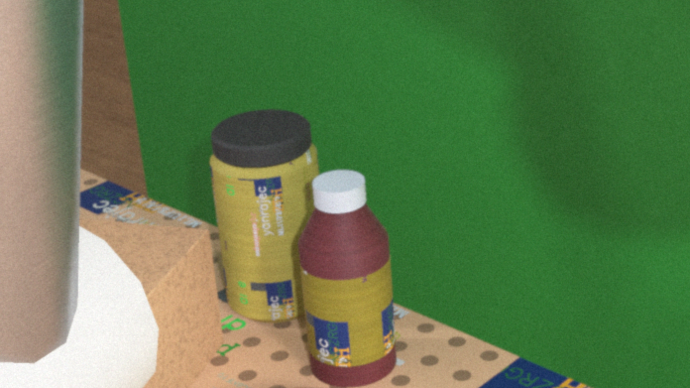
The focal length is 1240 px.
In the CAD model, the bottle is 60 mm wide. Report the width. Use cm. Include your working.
Physical size ≈ 6.0 cm (given)
So the width is 6.0 cm.
